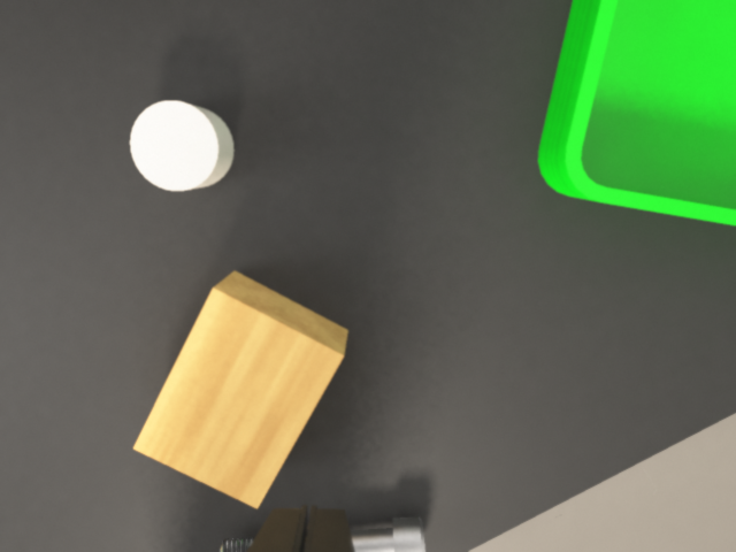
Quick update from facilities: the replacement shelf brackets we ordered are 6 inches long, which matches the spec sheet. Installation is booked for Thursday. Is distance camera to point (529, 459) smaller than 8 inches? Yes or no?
yes
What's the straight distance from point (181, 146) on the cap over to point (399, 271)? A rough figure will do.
approximately 2 inches
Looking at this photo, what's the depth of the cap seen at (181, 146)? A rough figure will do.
approximately 5 inches
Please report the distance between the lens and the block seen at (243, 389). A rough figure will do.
approximately 5 inches
